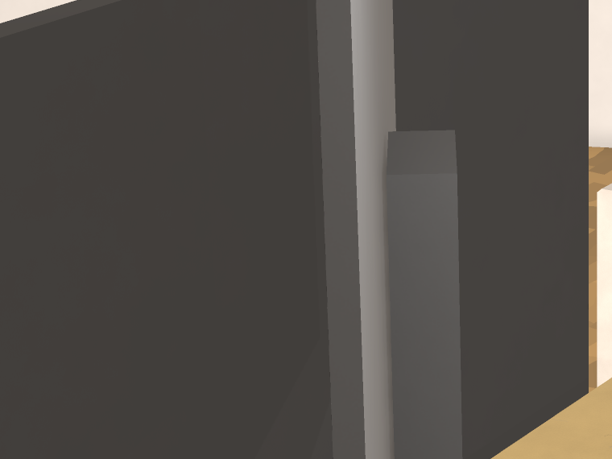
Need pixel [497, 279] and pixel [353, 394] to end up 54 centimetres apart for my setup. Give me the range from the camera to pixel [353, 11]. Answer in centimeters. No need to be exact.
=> 57 centimetres
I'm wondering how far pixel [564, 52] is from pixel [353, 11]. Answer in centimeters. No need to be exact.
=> 97 centimetres
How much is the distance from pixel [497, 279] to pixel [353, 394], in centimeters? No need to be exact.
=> 93 centimetres
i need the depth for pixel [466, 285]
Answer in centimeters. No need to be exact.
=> 147 centimetres
